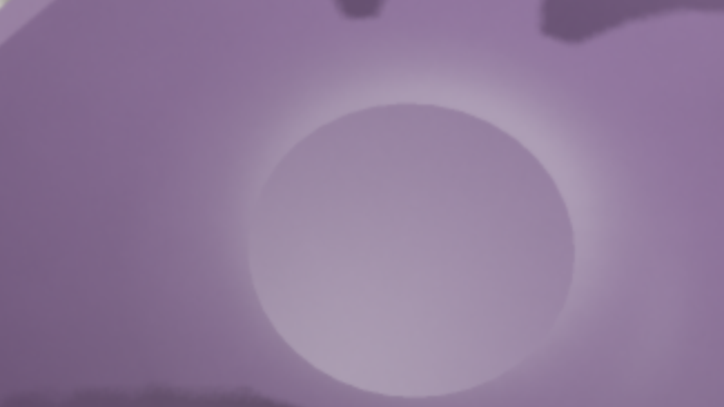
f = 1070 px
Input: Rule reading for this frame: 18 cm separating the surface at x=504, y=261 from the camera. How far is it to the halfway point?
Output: 9 cm
